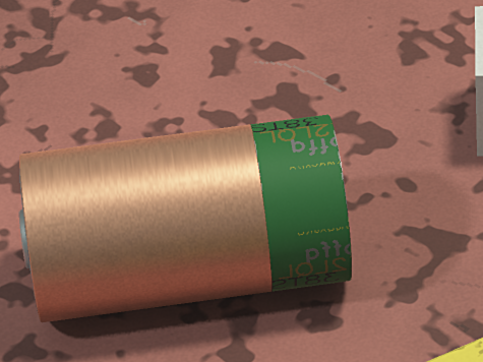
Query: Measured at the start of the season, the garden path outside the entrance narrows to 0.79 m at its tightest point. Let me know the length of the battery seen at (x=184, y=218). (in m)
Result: 0.06 m
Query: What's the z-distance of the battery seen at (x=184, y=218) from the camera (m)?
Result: 0.53 m
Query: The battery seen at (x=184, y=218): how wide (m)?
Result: 0.03 m
